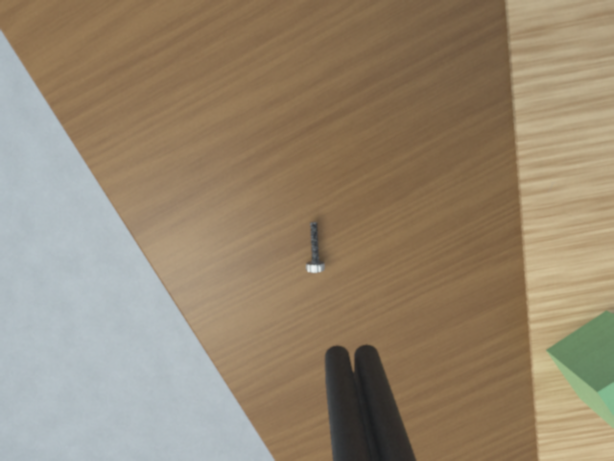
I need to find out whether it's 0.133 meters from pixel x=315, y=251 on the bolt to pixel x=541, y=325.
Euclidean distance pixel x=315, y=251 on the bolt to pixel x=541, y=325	0.13 meters
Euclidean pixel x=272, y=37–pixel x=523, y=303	0.187 meters
